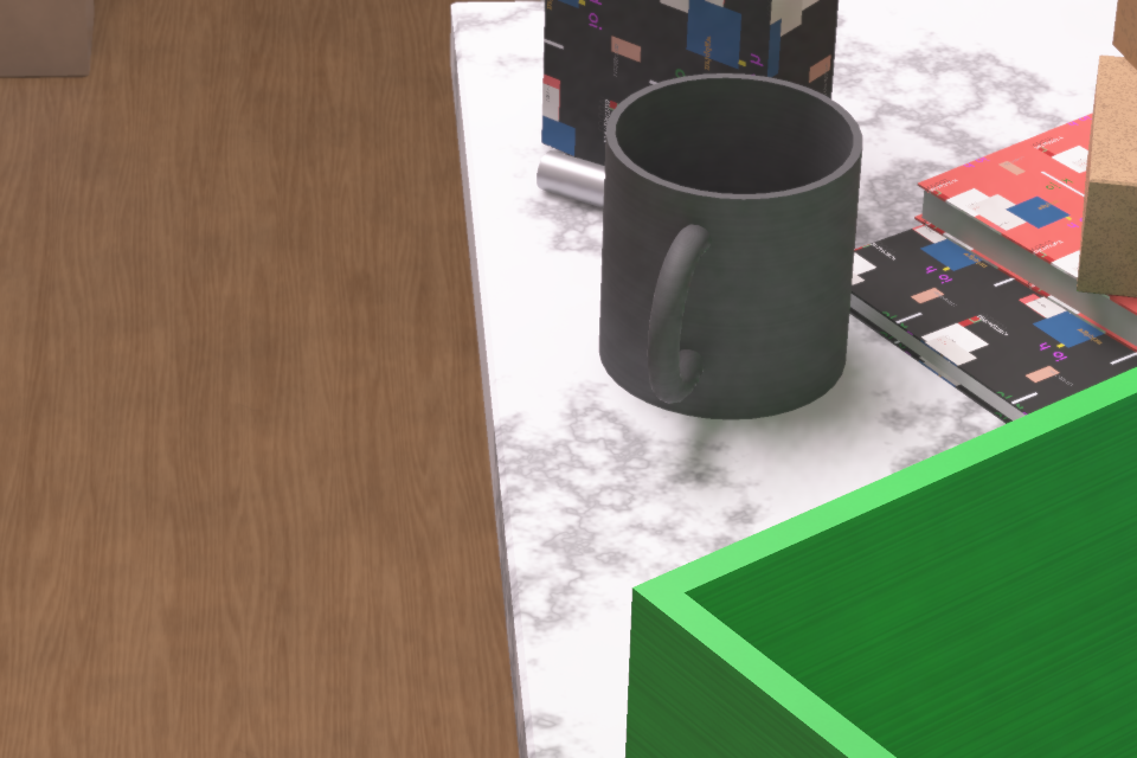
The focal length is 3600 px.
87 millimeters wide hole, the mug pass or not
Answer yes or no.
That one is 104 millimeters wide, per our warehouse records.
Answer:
no
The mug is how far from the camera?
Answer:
about 1464 millimeters
